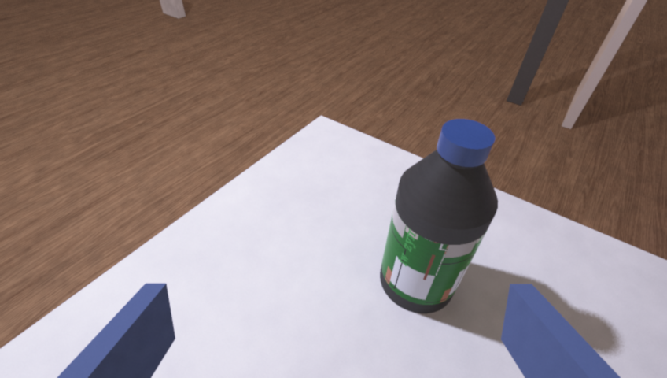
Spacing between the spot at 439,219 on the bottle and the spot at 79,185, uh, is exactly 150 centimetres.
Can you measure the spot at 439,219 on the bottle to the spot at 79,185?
150 centimetres
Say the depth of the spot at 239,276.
Around 32.1 centimetres
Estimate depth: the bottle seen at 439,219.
Around 22.2 centimetres
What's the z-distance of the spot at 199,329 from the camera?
Around 28.5 centimetres
